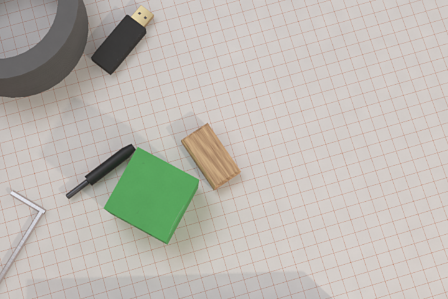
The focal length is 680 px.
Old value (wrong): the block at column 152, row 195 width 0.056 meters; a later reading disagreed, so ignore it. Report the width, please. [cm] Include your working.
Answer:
Distance from the camera ≈ 42.0 cm
Edges: (120, 178), (184, 212)
Size in pixels = sqrt((184 - 120)^2 + (212 - 178)^2) = 72 px
Actual size = distance from the camera * size in pixels / focal length = 42.0 * 72 / 680 = 4.4 cm
